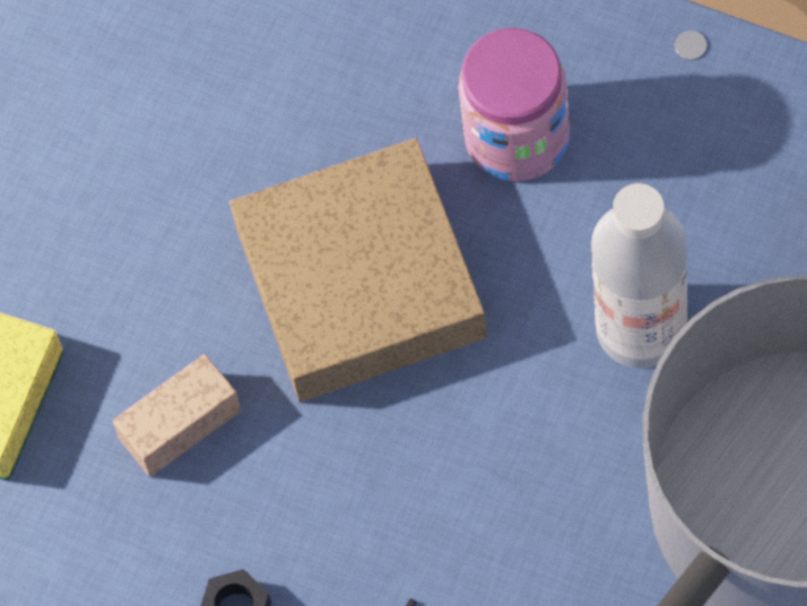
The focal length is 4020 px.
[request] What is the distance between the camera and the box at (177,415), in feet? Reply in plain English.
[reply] The camera is 8.2 feet from the box at (177,415).
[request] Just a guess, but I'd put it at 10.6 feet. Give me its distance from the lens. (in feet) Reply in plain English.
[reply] Close to 8.2 feet.
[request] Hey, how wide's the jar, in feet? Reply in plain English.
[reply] Somewhere near 0.2 feet.
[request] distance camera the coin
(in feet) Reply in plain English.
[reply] Approximately 8.7 feet.
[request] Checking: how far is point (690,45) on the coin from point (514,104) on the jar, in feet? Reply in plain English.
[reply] Straight line: 0.6 feet.
